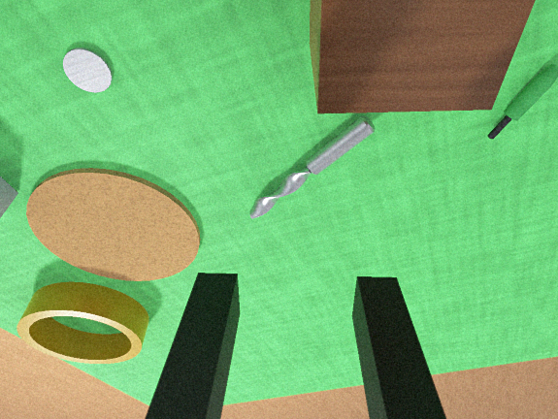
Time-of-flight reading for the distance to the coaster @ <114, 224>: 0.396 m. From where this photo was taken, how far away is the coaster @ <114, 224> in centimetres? Seen from the camera, the coaster @ <114, 224> lies at a depth of 39.6cm.
